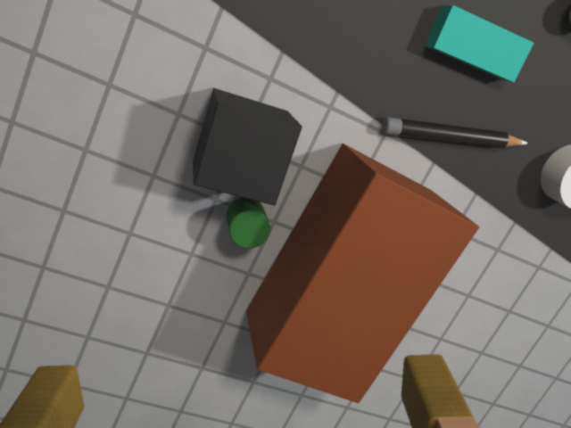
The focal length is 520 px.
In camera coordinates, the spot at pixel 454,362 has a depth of 45.9cm.
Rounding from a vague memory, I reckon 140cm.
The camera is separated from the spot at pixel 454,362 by 45.9cm.
